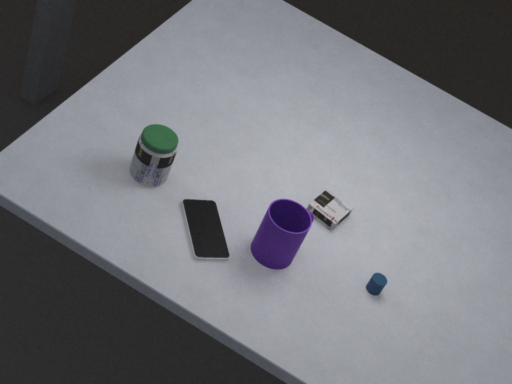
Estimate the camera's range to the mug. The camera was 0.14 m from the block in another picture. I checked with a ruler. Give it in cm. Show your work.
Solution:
Actual size ≈ 14.1 cm
Edge pixels: (265, 266), (296, 202)
Size in pixels = √((296 − 265)² + (266 − 202)²) = 71 px
Focal length ≈ 890 px
Distance = focal length × actual size ÷ size in pixels = 890 × 14.1 ÷ 71 = 176.7 cm
